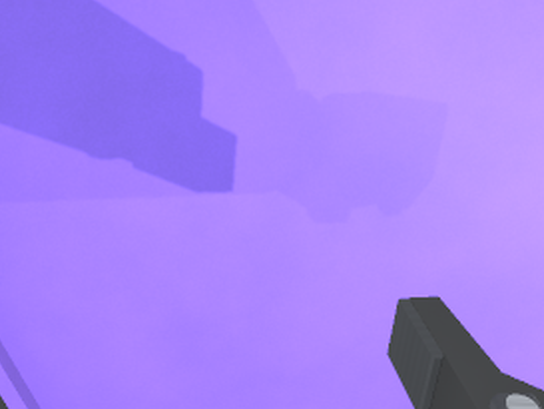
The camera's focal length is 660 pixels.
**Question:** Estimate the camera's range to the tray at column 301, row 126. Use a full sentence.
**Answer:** Seen from the camera, the tray at column 301, row 126 lies at a depth of 167 millimetres.

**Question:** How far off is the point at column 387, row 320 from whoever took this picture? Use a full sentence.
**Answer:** The point at column 387, row 320 has a depth from the camera of 204 millimetres.

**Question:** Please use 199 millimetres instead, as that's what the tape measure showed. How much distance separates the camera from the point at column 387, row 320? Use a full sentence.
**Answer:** The camera is separated from the point at column 387, row 320 by 199 millimetres.

